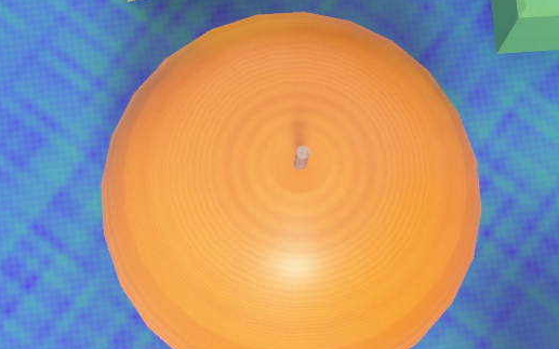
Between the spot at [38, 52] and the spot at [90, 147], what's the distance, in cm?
2.6
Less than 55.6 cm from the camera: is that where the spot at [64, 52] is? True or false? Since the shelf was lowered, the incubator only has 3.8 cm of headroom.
True.
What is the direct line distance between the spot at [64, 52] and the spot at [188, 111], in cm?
7.9
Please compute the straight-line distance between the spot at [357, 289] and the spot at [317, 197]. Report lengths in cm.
2
